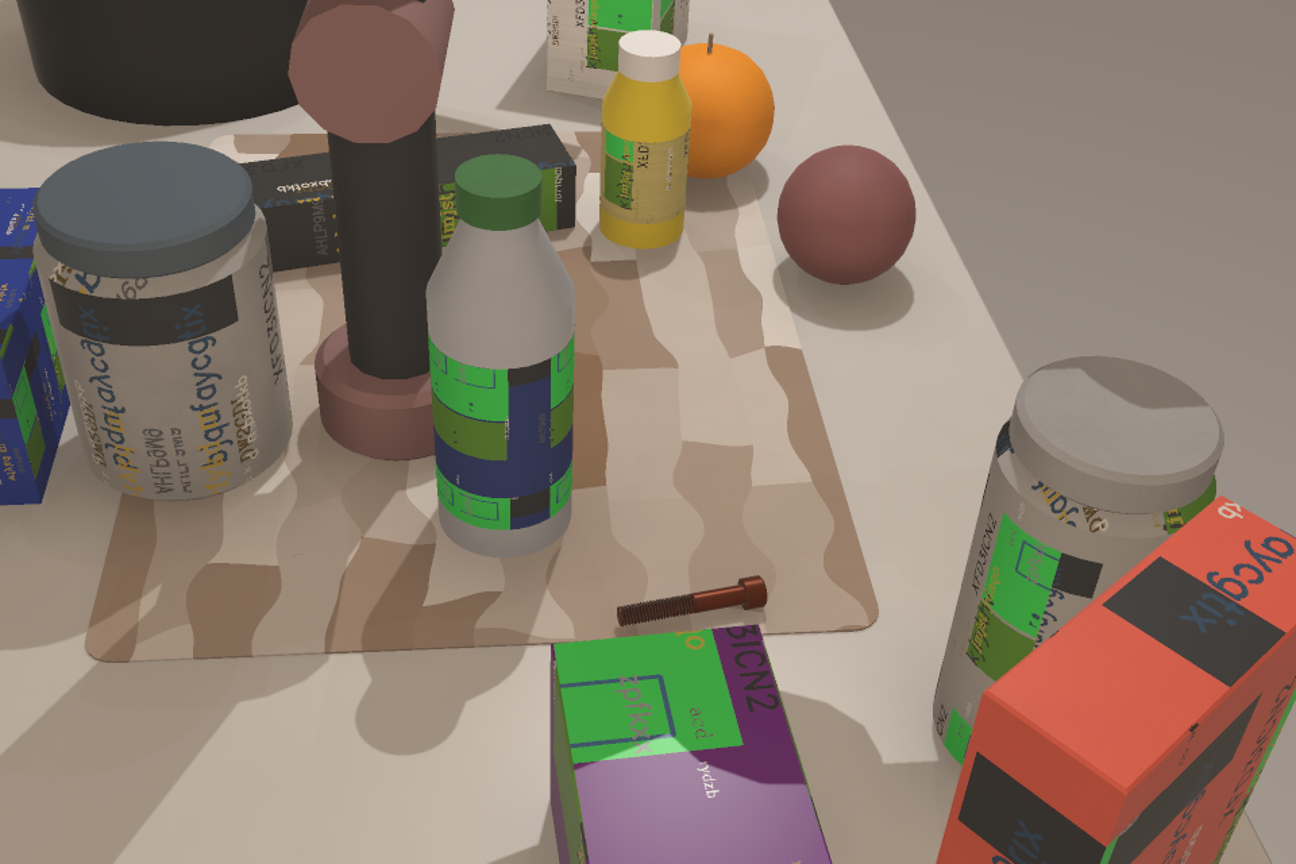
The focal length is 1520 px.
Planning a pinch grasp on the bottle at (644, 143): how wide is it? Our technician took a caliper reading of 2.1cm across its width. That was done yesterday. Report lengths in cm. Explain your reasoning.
Real span ≈ 2.1 cm (as stated)
Answer: 2.1 cm
